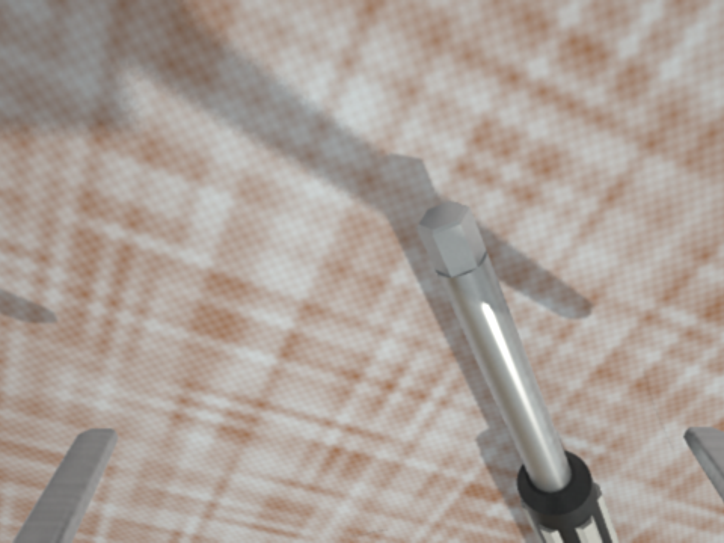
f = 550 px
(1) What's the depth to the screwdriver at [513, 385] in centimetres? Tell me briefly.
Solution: Roughly 11.1 centimetres.
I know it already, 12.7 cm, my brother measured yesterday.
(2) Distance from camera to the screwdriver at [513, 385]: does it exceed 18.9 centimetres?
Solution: No.
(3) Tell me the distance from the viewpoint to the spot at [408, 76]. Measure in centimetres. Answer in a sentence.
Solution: The camera is 10.4 centimetres from the spot at [408, 76].
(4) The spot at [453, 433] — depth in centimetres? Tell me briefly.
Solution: Depth: 16.1 centimetres.
